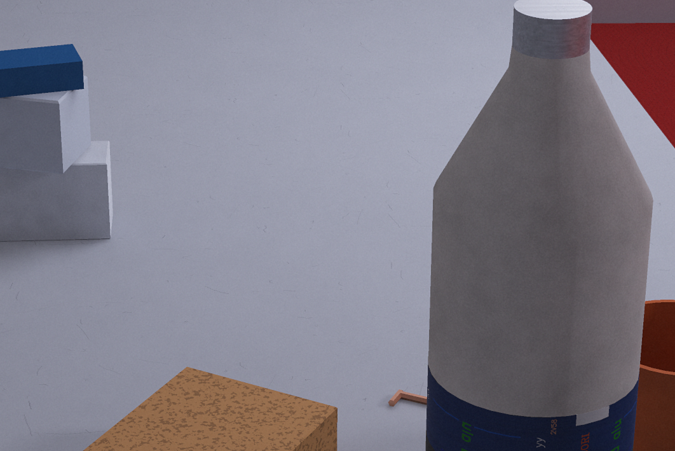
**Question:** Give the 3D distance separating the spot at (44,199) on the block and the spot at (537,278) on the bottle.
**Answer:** 58.9 cm.

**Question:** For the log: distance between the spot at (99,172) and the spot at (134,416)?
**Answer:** 30.3 cm.

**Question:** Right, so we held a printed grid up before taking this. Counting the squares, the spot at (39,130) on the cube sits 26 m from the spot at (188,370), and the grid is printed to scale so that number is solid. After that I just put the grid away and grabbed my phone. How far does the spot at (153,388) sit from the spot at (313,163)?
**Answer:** 34.4 cm.

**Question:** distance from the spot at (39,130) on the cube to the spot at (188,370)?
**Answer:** Roughly 26.3 cm. The 26 m figure must have the wrong number or unit.

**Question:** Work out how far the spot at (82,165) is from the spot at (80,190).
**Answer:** 1.8 cm.

